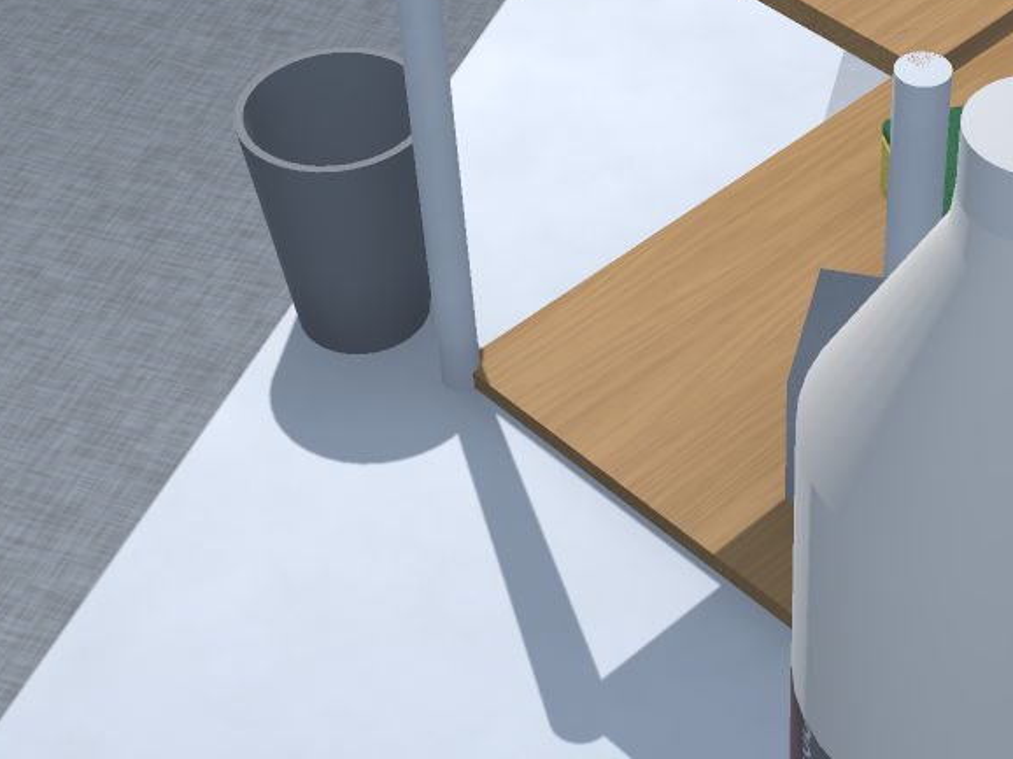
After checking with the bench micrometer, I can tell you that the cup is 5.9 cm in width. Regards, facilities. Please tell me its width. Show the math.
Real span ~ 5.9 cm (given)
There's nothing to calculate: the width is 5.9 cm.
